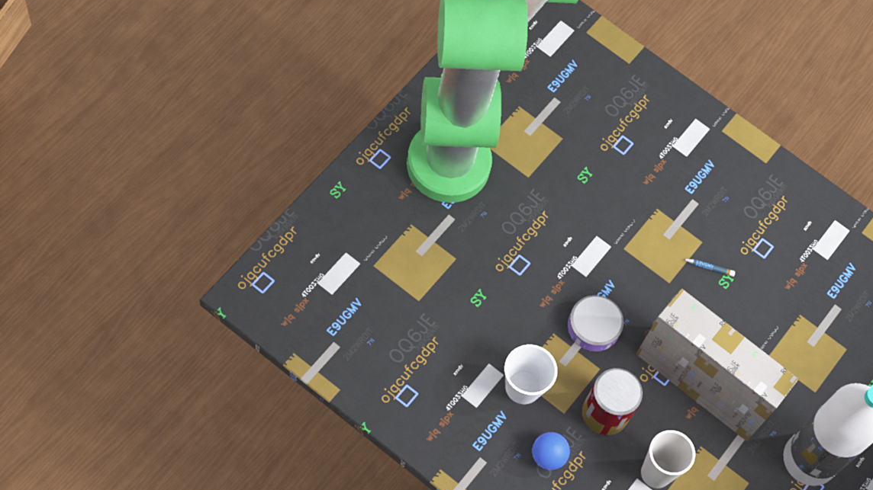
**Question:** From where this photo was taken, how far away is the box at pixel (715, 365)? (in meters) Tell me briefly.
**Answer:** Maybe 2.44 m.

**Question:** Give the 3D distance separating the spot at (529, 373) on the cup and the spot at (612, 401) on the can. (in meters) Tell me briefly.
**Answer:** 0.17 m

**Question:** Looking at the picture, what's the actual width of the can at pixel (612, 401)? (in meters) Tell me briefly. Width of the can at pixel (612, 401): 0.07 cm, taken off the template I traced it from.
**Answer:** That 0.07 cm doesn't fit this picture. I'd estimate 0.07 m.

